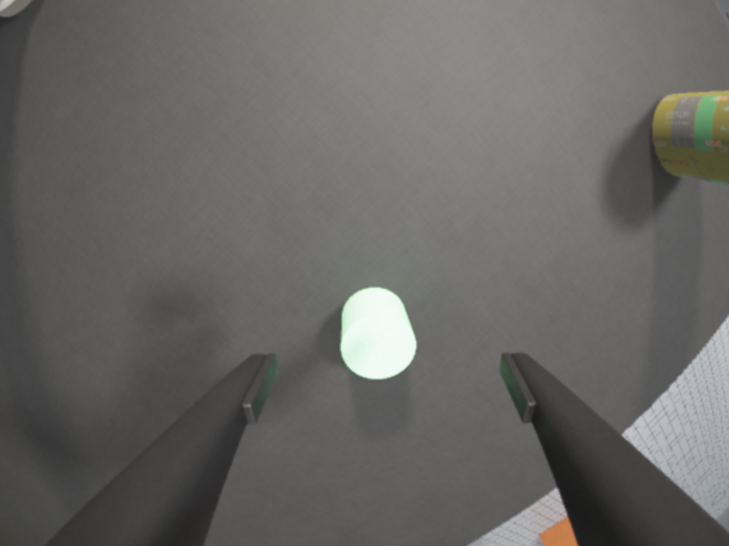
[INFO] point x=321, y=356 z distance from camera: 24.5 centimeters
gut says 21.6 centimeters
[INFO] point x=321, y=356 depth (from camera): 24.5 centimeters
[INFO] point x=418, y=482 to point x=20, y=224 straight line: 40.1 centimeters
